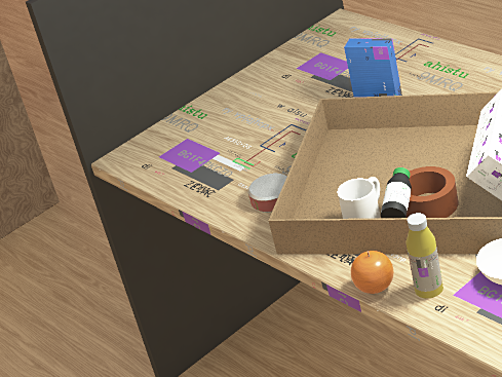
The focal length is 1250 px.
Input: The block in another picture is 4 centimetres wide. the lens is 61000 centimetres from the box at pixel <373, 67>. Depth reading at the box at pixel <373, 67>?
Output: Roughly 246 centimetres. The 61000 centimetres figure must have the wrong number or unit.
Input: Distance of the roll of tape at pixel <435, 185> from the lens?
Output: ~227 centimetres
